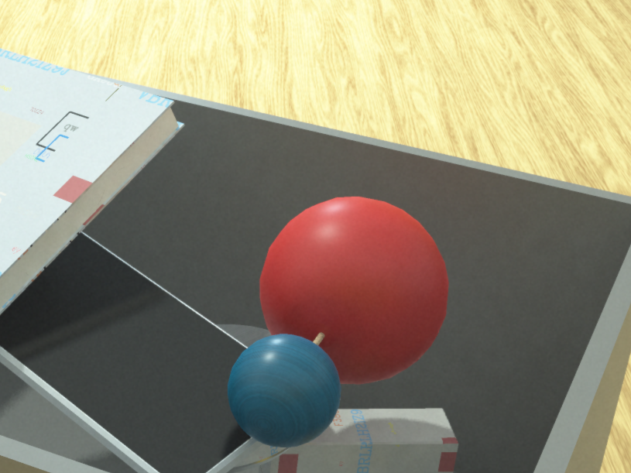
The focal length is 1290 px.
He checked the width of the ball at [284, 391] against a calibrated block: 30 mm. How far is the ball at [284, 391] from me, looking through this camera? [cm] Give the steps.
Actual span: about 3.0 cm (your figure)
Edges: (244, 351), (324, 430)
Span in pixels = sqrt((324 - 244)^2 + (430 - 351)^2) = 112 px
Depth = focal length * actual span / span in pixels = 1290 * 3.0 / 112 = 34.6 cm
